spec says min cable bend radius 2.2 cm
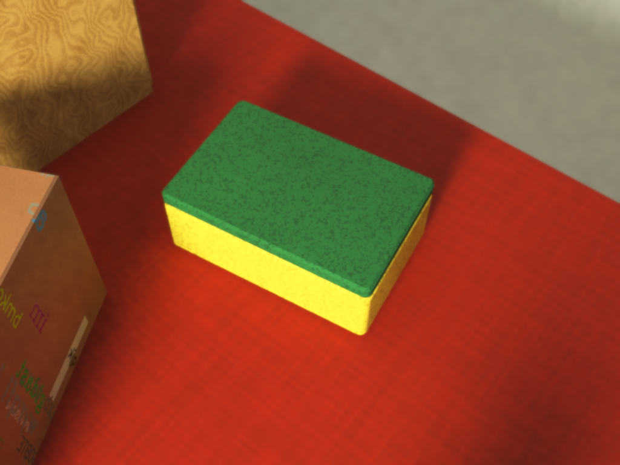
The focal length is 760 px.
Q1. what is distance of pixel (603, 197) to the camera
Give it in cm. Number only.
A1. 32.6

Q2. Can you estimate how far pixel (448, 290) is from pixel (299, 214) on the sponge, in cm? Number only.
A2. 6.9

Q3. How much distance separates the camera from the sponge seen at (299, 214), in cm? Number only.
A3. 27.7

